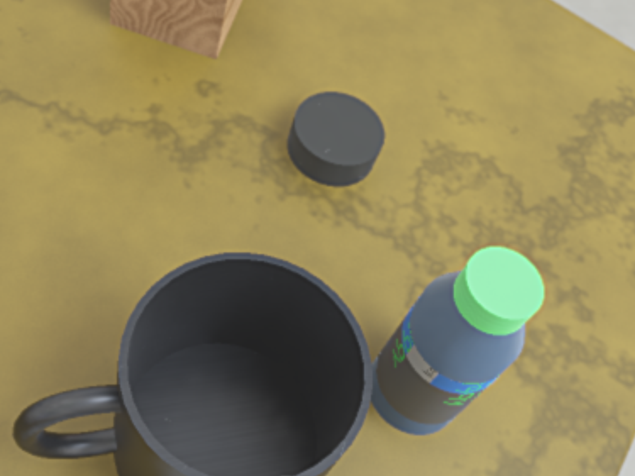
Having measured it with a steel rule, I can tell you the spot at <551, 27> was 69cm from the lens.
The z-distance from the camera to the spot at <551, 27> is 69cm.
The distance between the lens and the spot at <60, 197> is 50cm.
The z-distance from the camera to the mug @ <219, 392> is 45cm.
